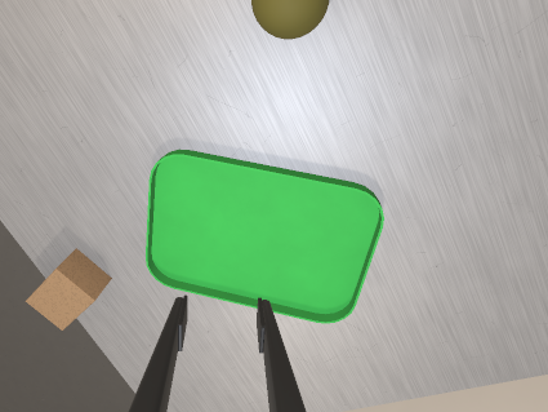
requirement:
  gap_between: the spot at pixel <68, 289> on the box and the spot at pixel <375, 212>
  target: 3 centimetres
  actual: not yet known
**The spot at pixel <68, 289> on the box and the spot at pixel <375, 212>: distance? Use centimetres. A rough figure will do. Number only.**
39

